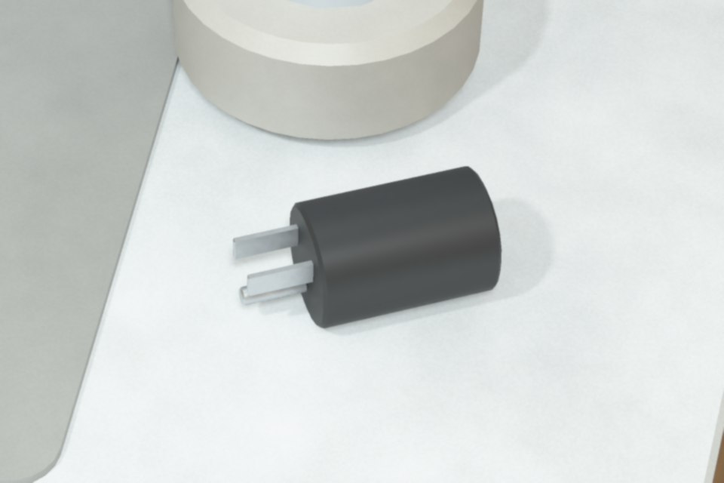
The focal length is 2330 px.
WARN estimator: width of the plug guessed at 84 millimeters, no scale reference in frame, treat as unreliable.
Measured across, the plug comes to 32 millimeters.
